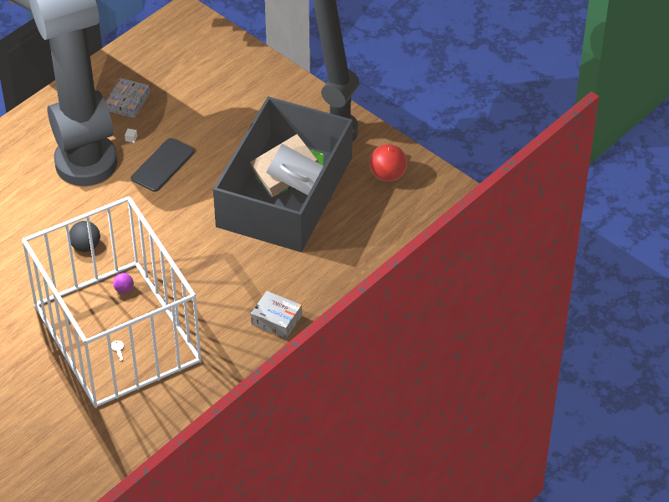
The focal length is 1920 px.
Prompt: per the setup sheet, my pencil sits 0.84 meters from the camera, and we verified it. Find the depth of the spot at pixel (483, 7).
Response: Relative to the camera, the spot at pixel (483, 7) sits at a depth of 6 meters.

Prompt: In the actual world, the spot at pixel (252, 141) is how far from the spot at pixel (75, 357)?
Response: The distance from the spot at pixel (252, 141) to the spot at pixel (75, 357) is 0.64 meters.

